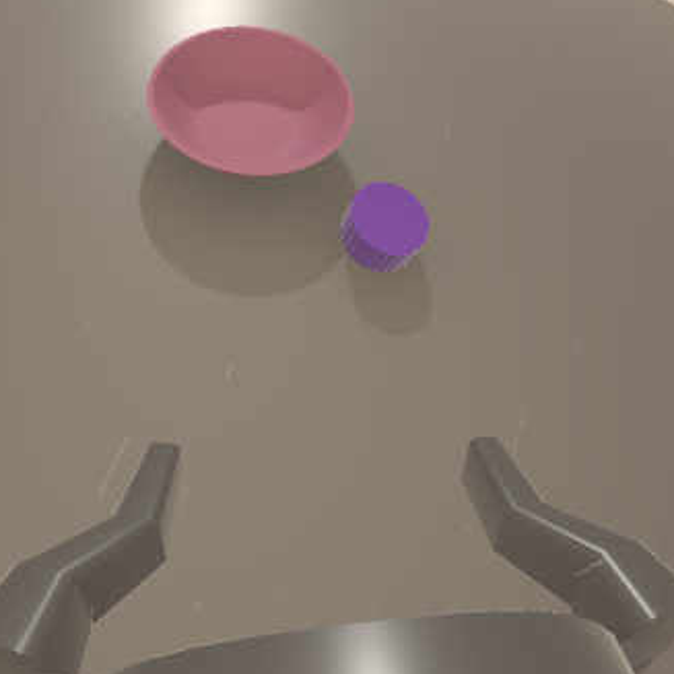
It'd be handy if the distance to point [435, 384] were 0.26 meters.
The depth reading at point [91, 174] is 0.21 meters.
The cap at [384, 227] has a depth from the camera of 0.22 meters.
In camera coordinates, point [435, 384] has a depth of 0.23 meters.
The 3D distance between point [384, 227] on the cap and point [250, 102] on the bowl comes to 0.1 meters.
